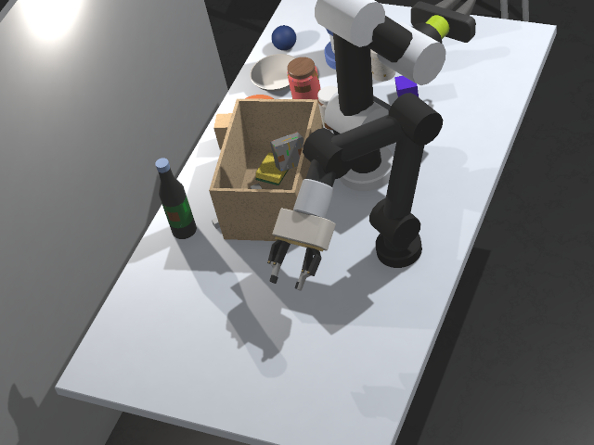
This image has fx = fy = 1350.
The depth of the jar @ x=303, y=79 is 3.3m.
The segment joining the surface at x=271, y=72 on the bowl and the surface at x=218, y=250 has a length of 0.6m.
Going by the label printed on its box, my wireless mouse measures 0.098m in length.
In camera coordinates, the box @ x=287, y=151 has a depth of 3.2m.
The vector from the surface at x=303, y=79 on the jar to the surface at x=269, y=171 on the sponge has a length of 0.3m.
